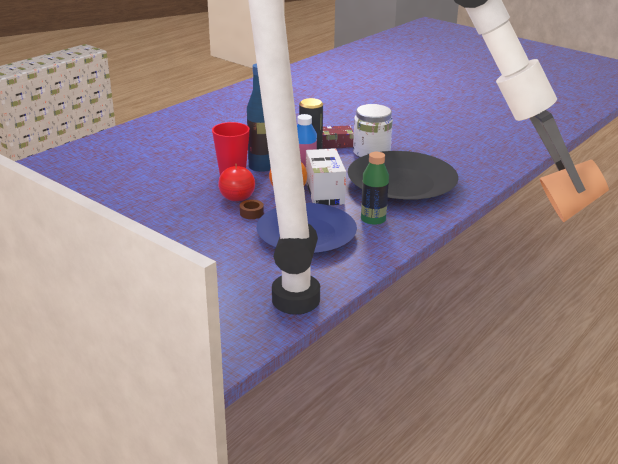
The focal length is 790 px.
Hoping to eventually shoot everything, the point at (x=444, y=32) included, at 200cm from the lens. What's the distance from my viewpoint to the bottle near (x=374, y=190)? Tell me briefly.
Maybe 151cm.

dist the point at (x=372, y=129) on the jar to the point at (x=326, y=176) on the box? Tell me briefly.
I get 24cm.

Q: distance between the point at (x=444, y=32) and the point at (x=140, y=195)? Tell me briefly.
The distance is about 148cm.

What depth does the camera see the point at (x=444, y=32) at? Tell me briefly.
Maybe 271cm.

